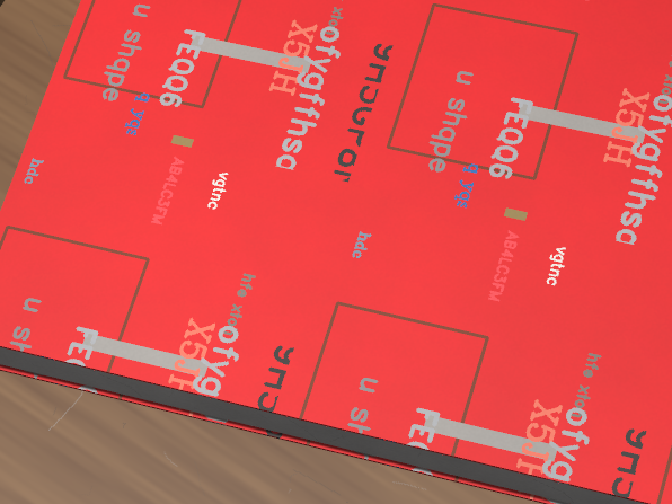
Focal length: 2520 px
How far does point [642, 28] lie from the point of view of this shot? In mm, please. About 719 mm.
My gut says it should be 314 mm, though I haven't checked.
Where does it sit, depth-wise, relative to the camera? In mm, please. About 719 mm.
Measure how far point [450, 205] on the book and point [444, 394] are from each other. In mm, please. About 57 mm.
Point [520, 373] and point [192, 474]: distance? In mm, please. About 95 mm.
